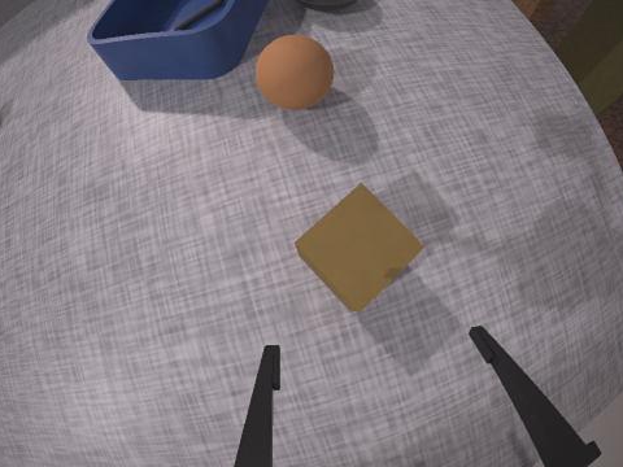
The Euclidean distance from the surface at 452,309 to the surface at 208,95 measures 274 mm.
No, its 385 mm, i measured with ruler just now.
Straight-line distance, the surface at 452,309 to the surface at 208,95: 385 mm.
